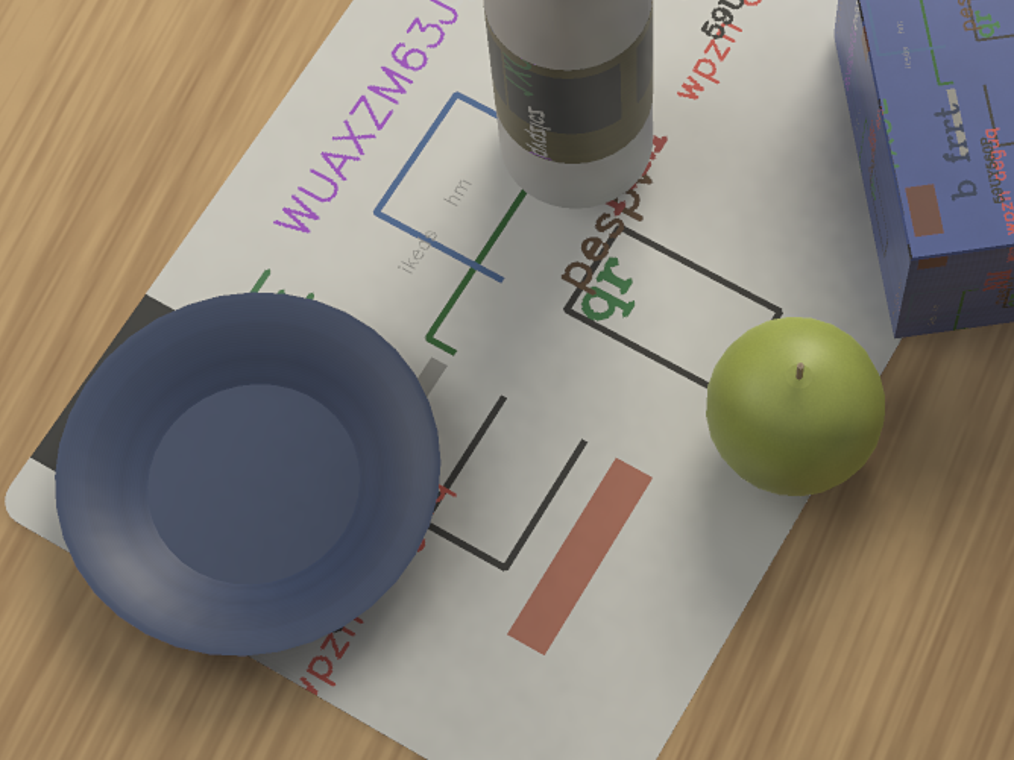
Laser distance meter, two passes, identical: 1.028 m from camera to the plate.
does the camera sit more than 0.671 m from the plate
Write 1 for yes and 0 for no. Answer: 1
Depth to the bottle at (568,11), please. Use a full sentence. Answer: Along the camera's viewing axis, the bottle at (568,11) is 0.941 m out.
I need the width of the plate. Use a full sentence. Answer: Measured across, the plate comes to 0.14 m.
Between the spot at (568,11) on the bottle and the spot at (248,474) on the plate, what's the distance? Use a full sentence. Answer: A string stretched from the spot at (568,11) on the bottle to the spot at (248,474) on the plate would measure 0.221 m.
